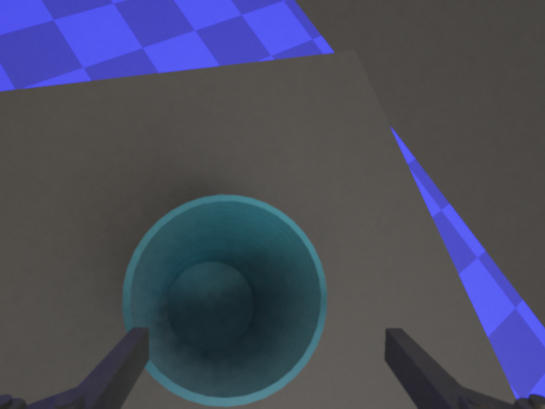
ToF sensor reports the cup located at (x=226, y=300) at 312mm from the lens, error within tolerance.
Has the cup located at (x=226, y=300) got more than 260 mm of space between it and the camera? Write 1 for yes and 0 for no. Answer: 1
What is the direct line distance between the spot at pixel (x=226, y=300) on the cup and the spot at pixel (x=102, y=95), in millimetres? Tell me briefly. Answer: Straight line: 232 mm.
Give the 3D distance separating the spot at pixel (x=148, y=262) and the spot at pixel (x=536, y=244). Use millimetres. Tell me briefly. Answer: It comes to 2427 mm.
